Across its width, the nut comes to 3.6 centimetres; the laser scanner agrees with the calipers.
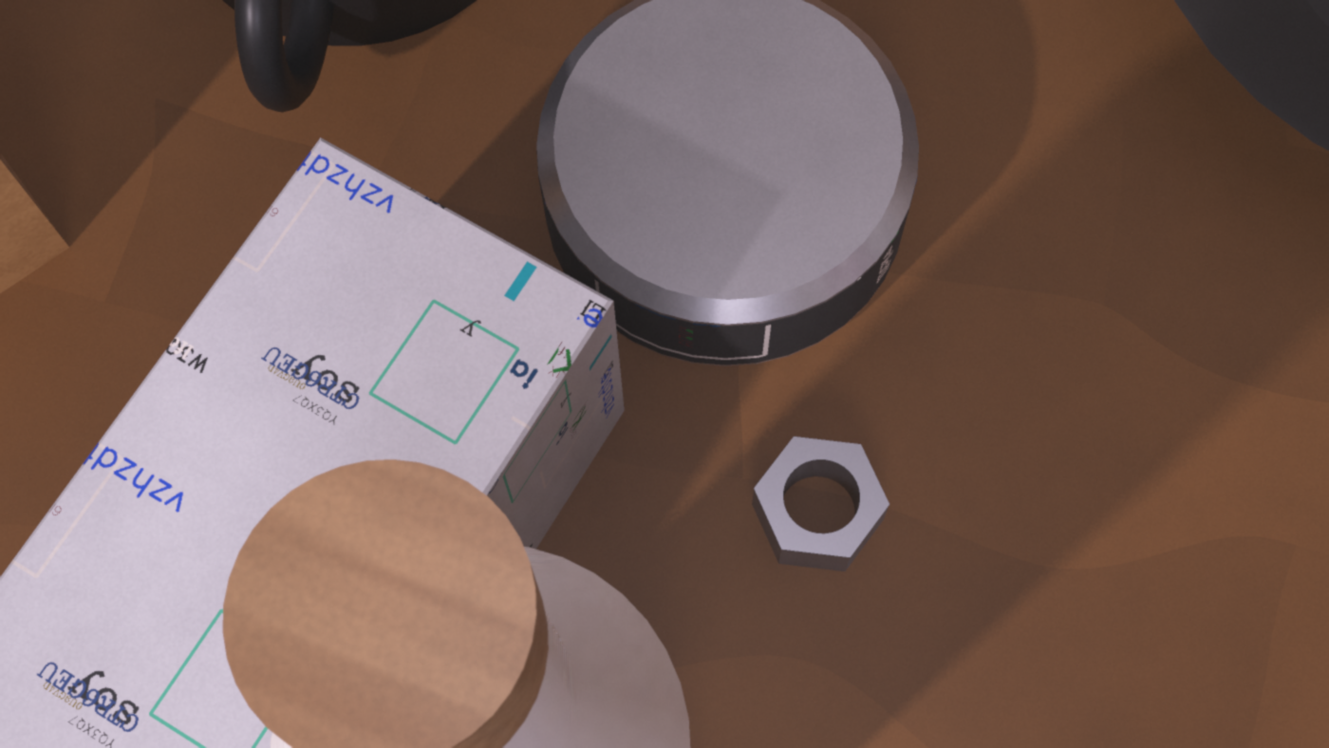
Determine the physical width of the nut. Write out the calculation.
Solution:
True size = 3.6 cm (as stated)
Answer: 3.6 cm
